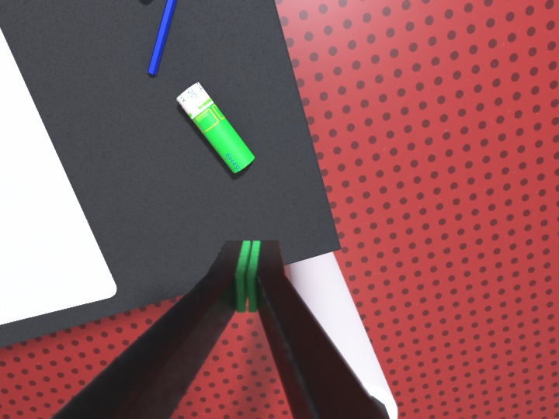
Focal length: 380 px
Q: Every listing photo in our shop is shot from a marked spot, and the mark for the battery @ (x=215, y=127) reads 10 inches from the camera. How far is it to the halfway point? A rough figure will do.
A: Going by the figure you gave, it's 5 inches.
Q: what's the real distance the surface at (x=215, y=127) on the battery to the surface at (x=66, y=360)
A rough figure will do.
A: It comes to 40 inches.
